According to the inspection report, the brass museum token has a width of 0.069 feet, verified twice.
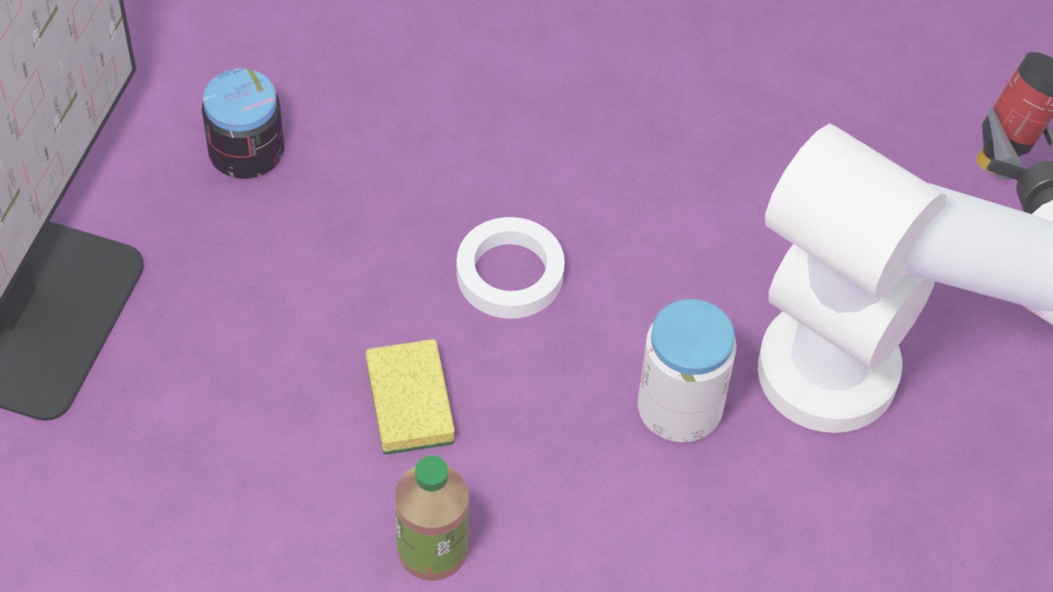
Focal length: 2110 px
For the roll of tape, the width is 0.4 feet.
